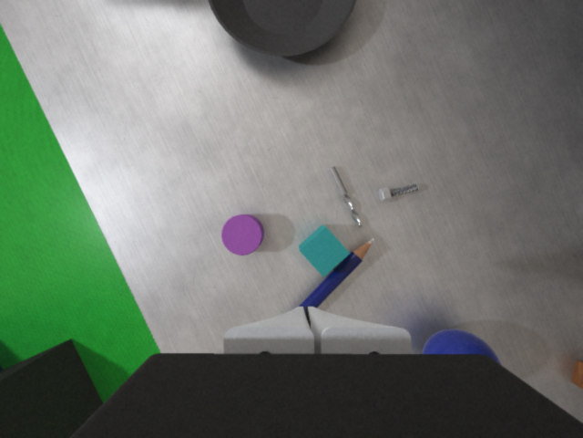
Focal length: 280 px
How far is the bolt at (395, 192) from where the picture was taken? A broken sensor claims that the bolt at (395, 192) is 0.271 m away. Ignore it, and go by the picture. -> About 0.28 m
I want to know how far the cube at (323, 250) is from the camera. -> About 0.258 m
